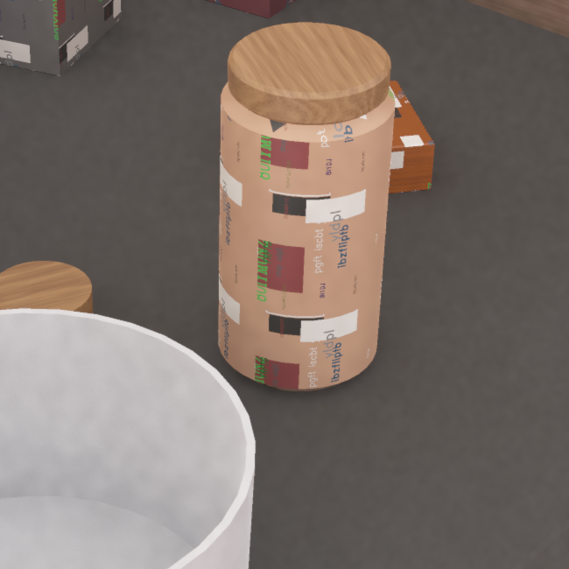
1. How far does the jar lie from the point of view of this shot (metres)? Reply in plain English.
The jar sits about 0.742 m away.
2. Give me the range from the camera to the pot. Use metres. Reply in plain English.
Its depth is about 0.736 m.
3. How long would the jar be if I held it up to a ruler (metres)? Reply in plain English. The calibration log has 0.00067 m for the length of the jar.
About 0.162 m, going by the photo. Is 0.00067 m a typo?
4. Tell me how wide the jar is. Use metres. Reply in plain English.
0.071 m or so.
